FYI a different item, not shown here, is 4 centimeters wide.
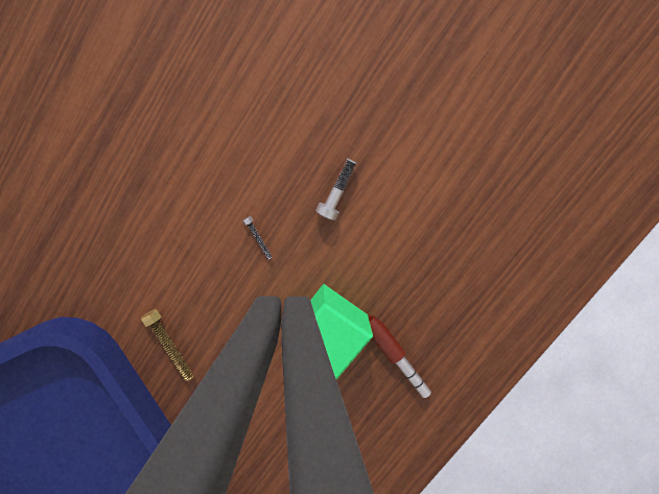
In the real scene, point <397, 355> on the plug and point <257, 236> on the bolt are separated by 9.9 centimeters, point to point.
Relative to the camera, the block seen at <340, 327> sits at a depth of 23.5 centimeters.
